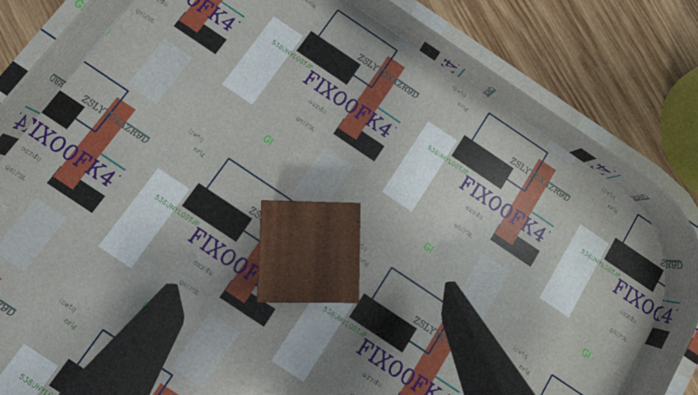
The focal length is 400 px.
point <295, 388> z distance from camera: 138 mm.
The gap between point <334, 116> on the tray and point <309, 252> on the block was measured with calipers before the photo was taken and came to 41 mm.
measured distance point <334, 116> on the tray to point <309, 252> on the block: 41 mm.
